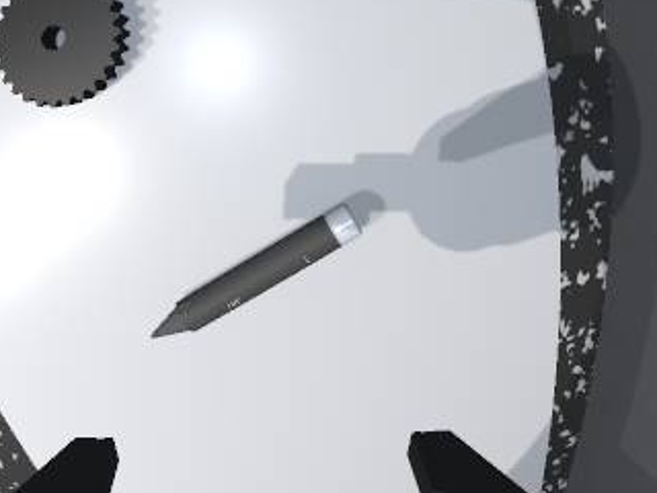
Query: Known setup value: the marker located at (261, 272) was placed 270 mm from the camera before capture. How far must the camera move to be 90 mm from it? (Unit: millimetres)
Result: 180 mm.
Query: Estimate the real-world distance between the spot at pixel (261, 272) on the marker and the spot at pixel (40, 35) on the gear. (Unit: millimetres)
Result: Approx. 176 mm.
